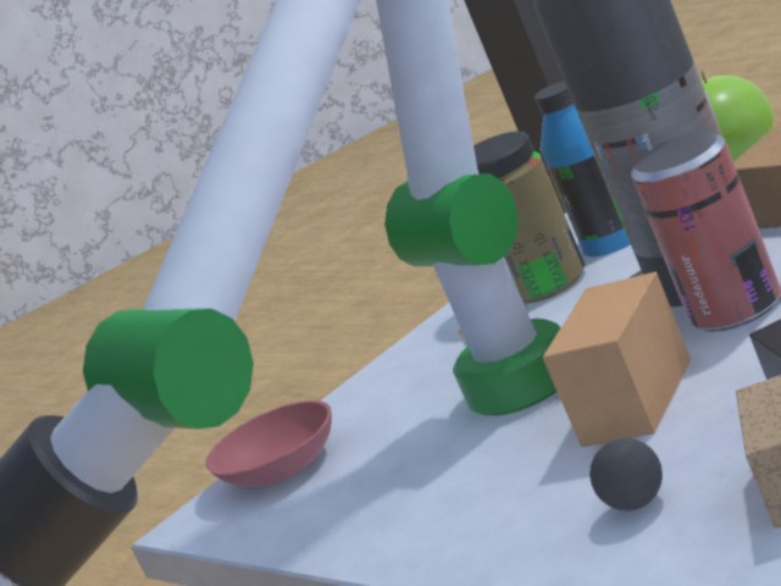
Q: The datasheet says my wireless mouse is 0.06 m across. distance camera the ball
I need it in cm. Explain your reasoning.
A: Physical size ≈ 4.2 cm
Edge pixels: (590, 473), (662, 473)
Apparent size = 662 − 590 = 72 px
Focal length ≈ 2130 px
Depth = focal length × physical size / apparent size = 2130 × 4.2 / 72 = 124.2 cm
